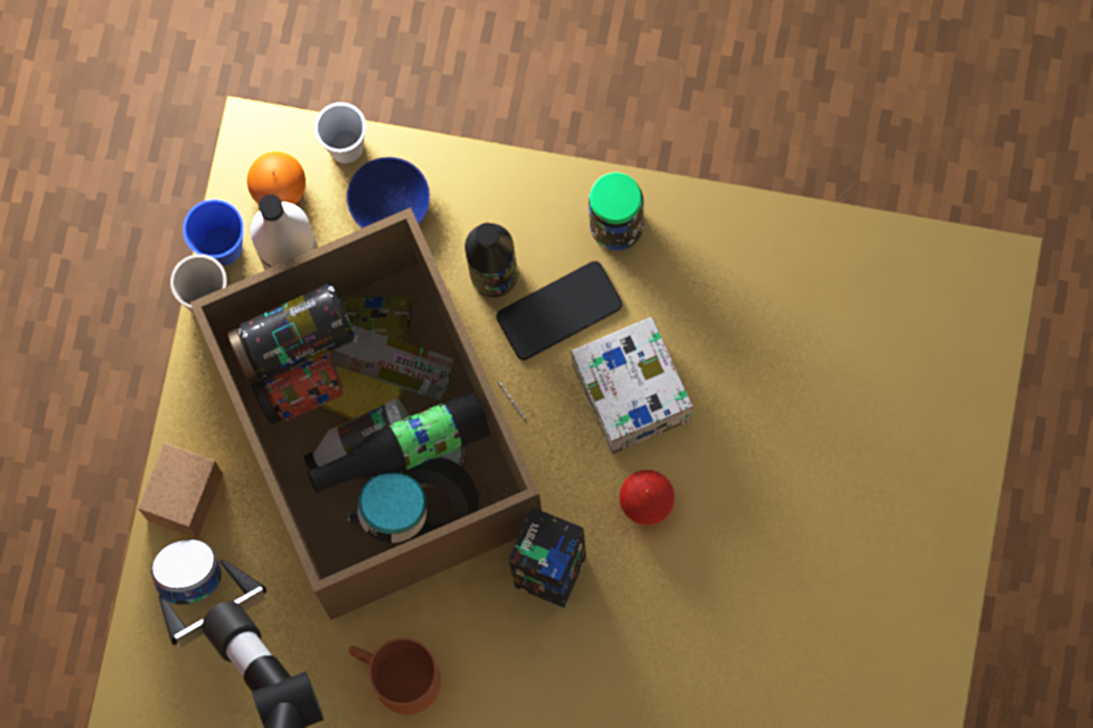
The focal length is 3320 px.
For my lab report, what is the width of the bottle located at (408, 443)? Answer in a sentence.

The bottle located at (408, 443) has a width of 0.06m.

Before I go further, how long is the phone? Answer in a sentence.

The true length of the phone, not its pixel size, is 0.15m.

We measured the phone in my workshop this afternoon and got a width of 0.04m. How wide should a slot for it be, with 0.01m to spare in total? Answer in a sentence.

It works out to 0.05m.

